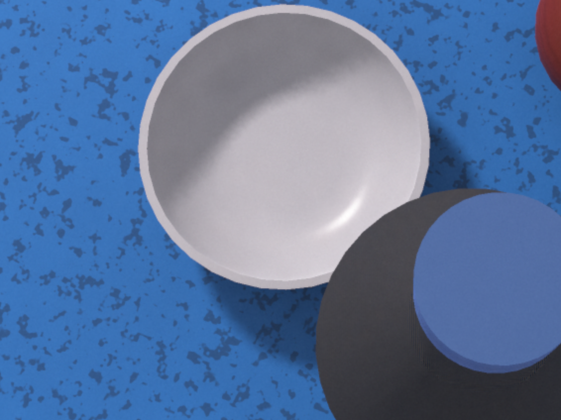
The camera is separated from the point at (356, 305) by 36.9 cm.
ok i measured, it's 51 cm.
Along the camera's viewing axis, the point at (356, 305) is 51 cm out.
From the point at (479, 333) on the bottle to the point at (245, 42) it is 44.5 cm.
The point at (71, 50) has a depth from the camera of 83.4 cm.
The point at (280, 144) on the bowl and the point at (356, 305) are 30.9 cm apart.
